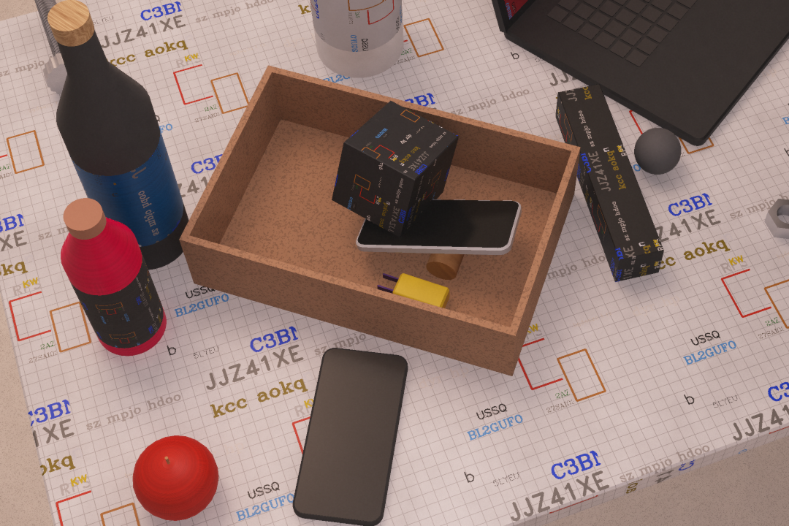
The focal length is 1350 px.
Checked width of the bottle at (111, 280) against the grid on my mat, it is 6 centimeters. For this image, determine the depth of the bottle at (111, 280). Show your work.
Physical size ≈ 6.0 cm (from the question)
Opposite edges: (74, 290), (145, 262)
Size in the image = √((145 − 74)² + (290 − 262)²) = 76 px
Distance = focal length × physical size / size in the image = 1350 × 6.0 / 76 = 106.6 cm
